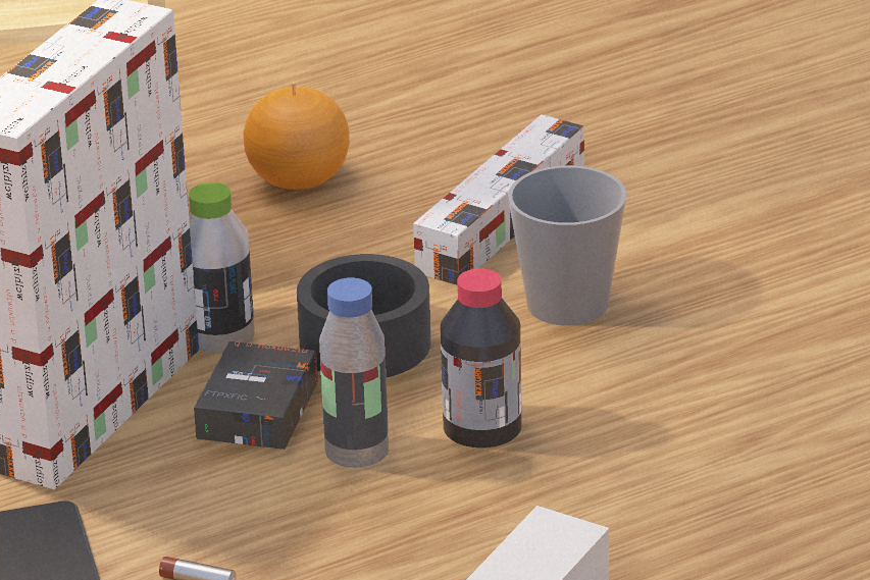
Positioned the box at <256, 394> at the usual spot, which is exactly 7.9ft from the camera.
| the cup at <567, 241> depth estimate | 8.1ft |
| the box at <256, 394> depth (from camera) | 7.9ft |
